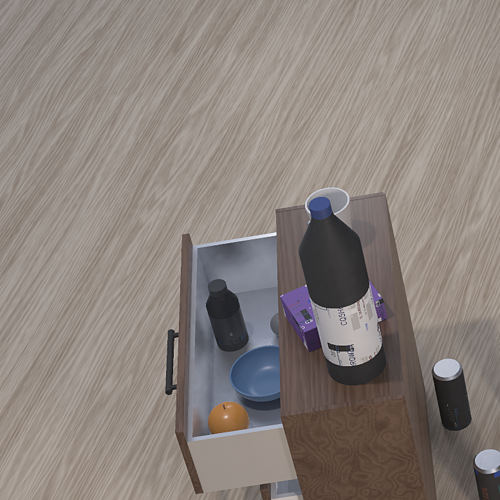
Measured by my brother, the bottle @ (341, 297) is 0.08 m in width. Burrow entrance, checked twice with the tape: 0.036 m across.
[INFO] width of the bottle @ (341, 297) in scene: 0.08 m
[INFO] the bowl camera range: 2.77 m
